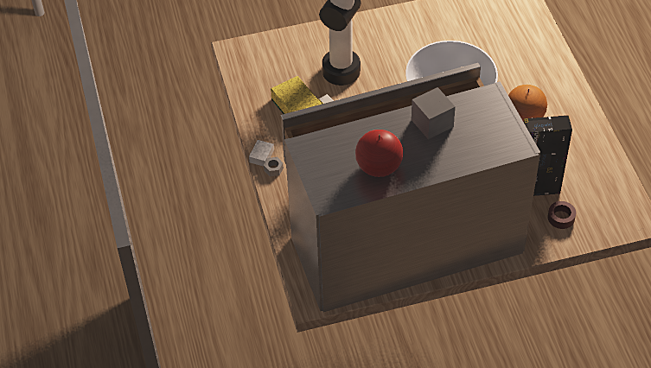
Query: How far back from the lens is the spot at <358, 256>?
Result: It's about 2.3 m away.
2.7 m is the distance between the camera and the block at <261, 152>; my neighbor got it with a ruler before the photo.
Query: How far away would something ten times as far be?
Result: Going by the figure you gave, it's 27 m.
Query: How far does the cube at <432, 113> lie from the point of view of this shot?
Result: 2.3 m from the camera.
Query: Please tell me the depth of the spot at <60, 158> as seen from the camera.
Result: It's 3.9 m away.
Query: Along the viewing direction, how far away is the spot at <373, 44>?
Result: 2.9 m from the camera.
